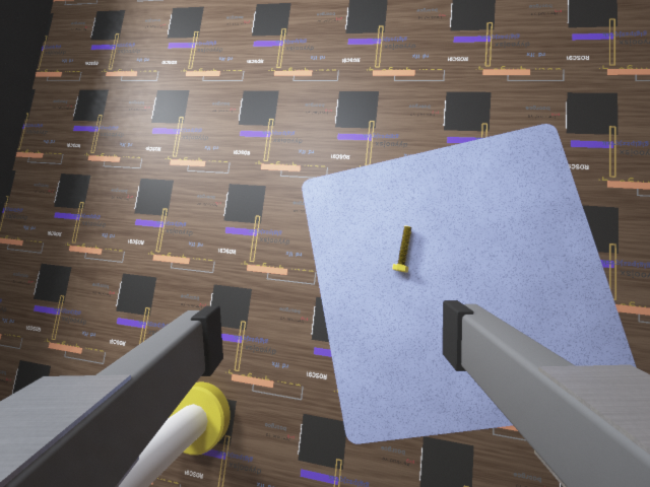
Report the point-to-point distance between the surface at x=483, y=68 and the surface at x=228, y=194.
43 cm
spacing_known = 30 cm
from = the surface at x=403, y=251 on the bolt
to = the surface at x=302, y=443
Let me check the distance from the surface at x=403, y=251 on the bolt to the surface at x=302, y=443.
30 cm
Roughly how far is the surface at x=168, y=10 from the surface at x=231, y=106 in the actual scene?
24 cm
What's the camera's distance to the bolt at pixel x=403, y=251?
41 cm
